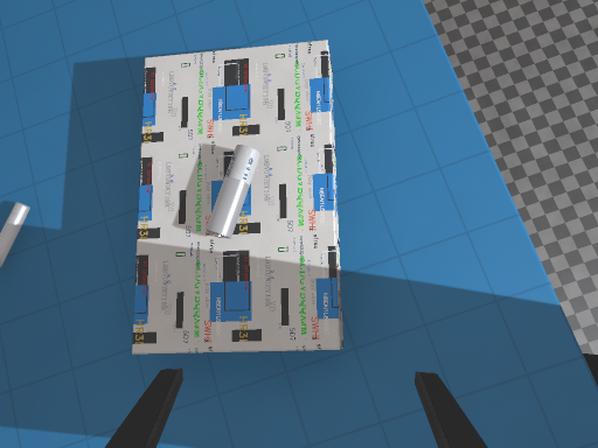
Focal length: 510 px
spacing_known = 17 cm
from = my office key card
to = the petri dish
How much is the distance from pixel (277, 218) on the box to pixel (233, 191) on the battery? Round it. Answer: about 3 cm
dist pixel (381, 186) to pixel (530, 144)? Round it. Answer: about 95 cm
